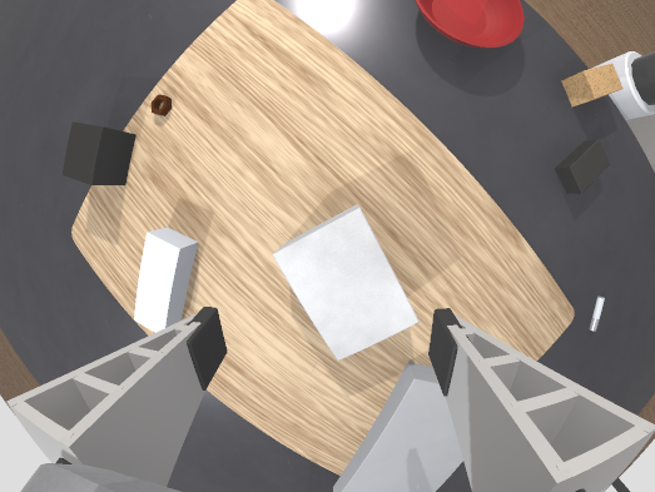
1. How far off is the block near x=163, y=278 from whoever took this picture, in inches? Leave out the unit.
9.4
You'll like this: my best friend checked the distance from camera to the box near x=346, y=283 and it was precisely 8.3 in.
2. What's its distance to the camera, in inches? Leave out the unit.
8.3
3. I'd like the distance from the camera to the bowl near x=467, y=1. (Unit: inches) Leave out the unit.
8.1
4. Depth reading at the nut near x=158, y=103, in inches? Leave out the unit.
9.6
